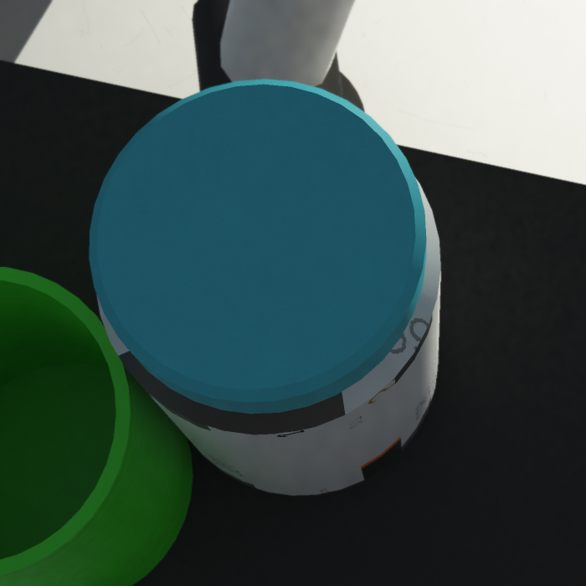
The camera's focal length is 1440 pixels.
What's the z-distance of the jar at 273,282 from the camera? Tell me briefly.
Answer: Roughly 27.1 centimetres from the viewpoint.
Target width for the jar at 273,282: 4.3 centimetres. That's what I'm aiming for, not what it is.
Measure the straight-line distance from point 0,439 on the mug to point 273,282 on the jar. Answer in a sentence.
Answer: It comes to 13.6 centimetres.
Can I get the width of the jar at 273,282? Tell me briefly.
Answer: About 6.8 centimetres.
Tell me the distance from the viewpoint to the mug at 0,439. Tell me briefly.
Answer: About 38.3 centimetres from the camera.
